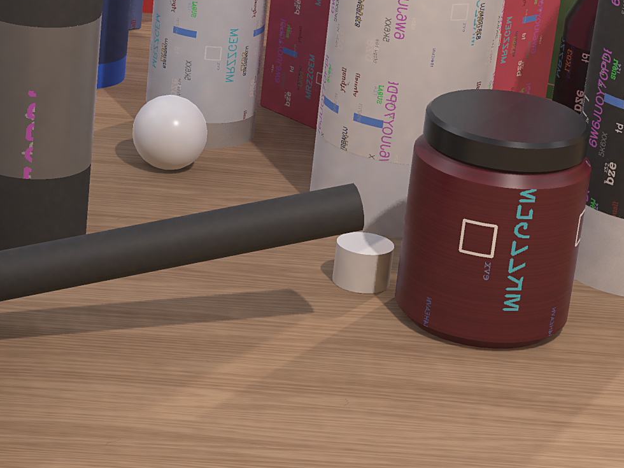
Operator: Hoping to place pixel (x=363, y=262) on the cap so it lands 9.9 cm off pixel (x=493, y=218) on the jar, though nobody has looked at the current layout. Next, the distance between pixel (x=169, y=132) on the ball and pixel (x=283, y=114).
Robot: Around 13.7 cm.
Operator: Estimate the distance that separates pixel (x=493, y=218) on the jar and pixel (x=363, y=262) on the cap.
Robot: Around 9 cm.
